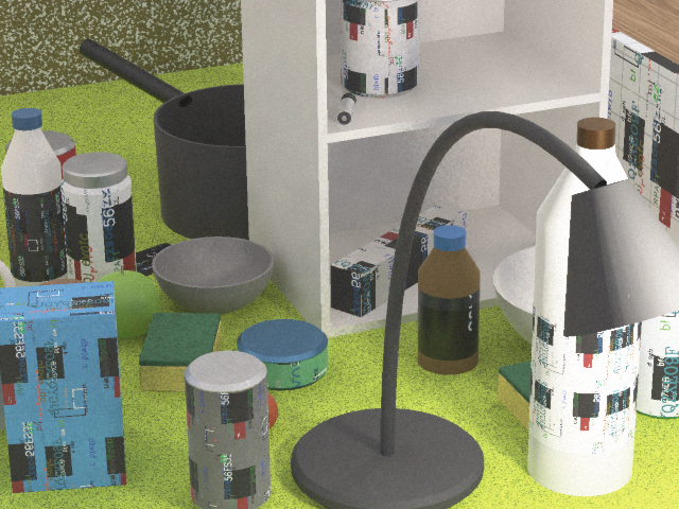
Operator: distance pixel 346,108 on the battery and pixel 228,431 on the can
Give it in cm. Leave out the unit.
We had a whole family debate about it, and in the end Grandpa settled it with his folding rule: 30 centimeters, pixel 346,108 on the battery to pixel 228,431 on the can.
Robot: 30
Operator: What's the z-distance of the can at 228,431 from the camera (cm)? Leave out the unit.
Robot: 113
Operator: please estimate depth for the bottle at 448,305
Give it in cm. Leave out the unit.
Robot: 131
